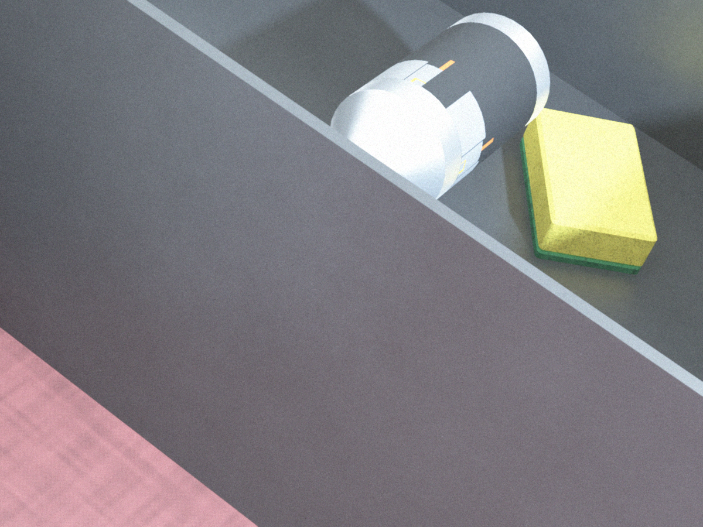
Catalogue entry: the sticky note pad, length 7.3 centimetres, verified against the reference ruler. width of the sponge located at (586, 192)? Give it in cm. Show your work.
Depth ≈ 90.9 cm
Opposite edges: (526, 199), (645, 183)
Size in the image = √((645 − 526)² + (199 − 183)²) = 120 px
Focal length ≈ 1630 px
True size = depth × size in the image / focal length = 90.9 × 120 / 1630 = 6.7 cm
